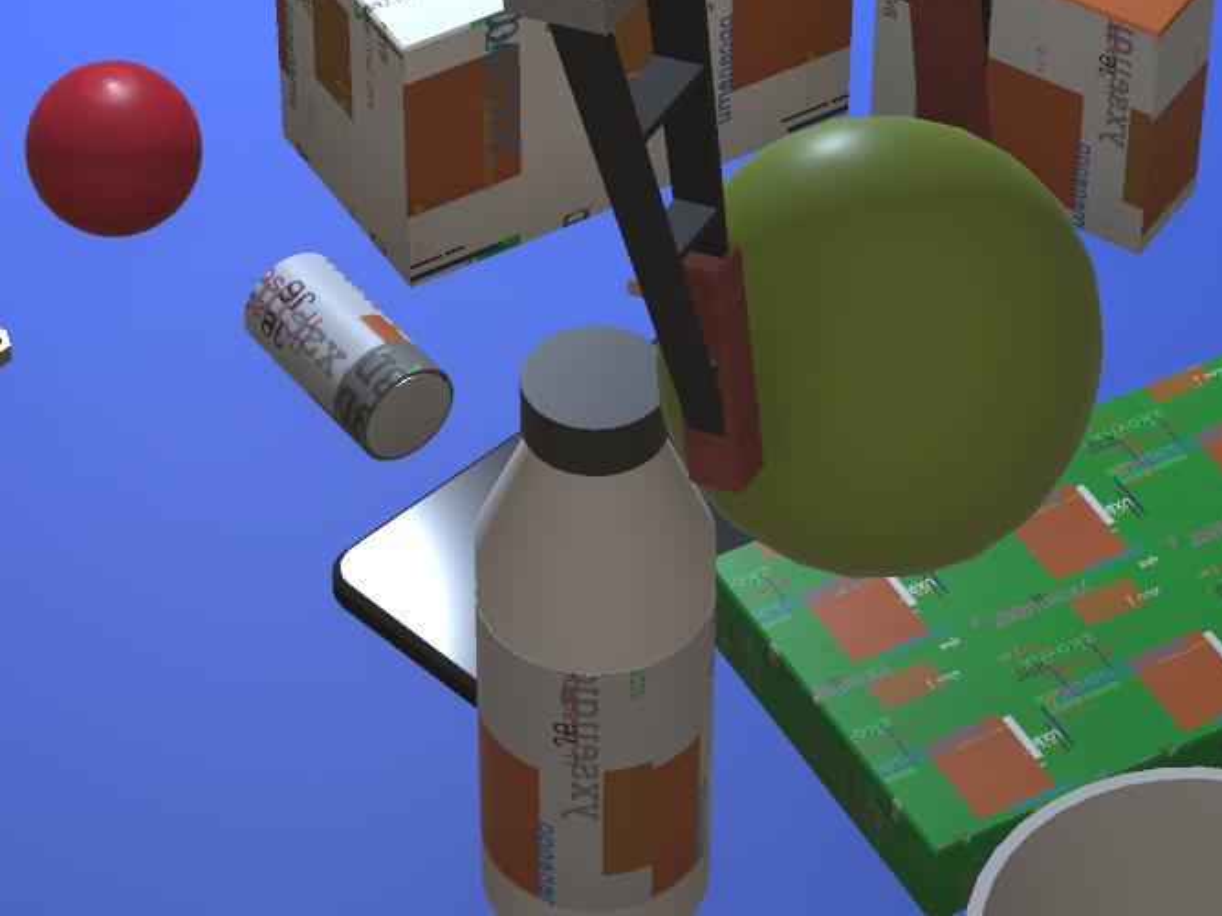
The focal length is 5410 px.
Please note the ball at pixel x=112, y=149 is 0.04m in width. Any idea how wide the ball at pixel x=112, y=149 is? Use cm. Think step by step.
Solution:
Actual span ≈ 4.0 cm (as stated)
So the width is 4.0 cm.
